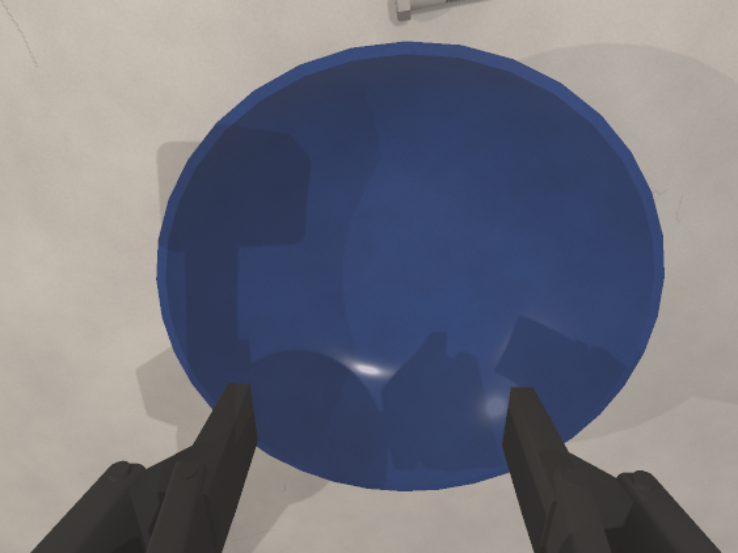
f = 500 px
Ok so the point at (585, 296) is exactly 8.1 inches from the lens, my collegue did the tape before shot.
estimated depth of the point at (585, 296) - 8.1 inches
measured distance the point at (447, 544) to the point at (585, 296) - 7.9 inches
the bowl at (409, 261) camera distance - 8.9 inches
